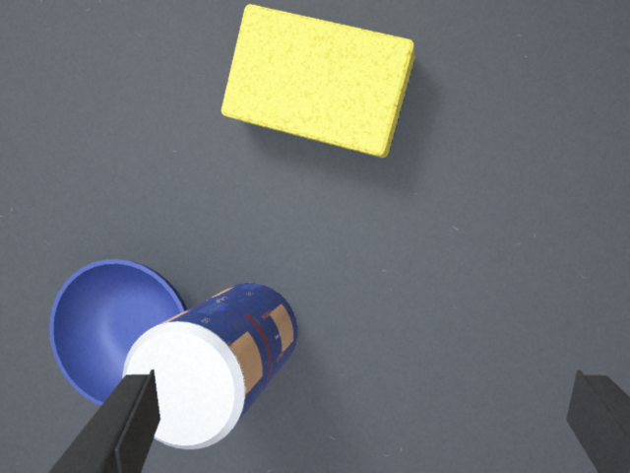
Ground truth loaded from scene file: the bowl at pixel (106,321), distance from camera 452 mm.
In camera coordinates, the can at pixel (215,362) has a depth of 296 mm.
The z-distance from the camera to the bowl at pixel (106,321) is 452 mm.
